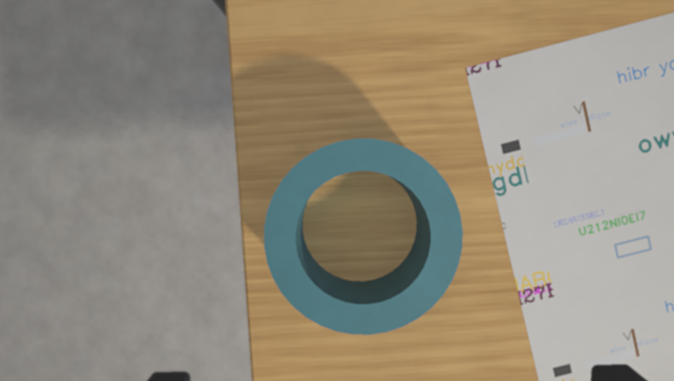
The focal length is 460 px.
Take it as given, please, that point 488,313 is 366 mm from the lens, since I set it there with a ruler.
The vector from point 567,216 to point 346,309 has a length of 193 mm.
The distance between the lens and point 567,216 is 359 mm.
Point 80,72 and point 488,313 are 1385 mm apart.
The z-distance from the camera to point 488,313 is 366 mm.
